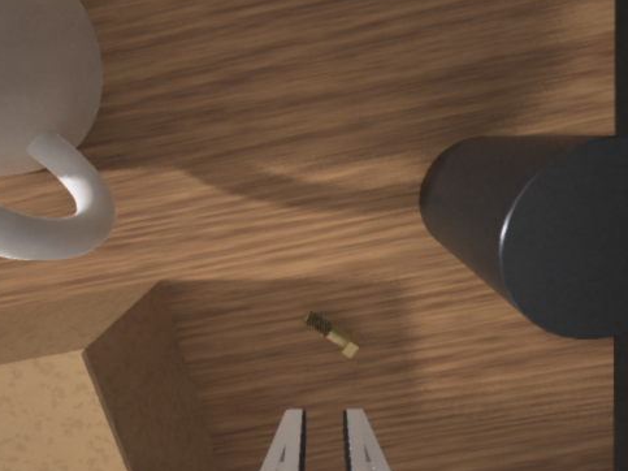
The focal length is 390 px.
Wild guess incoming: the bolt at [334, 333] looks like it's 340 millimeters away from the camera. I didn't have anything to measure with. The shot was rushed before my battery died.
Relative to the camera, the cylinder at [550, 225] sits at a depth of 78 millimeters.
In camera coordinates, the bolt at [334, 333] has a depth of 148 millimeters.
